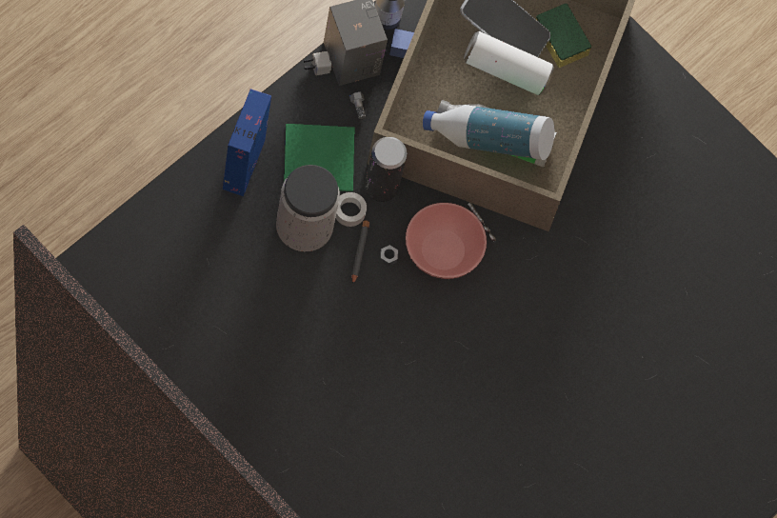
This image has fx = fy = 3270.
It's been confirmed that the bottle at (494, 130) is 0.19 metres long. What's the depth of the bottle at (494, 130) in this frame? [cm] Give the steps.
Physical size ~ 19.0 cm, as given
Opposite edges: (423, 119), (553, 139)
Apparent size = sqrt((553 - 423)**2 + (139 - 119)**2) = 132 px
Depth = focal length * physical size / apparent size = 3270 * 19.0 / 132 = 470.7 cm
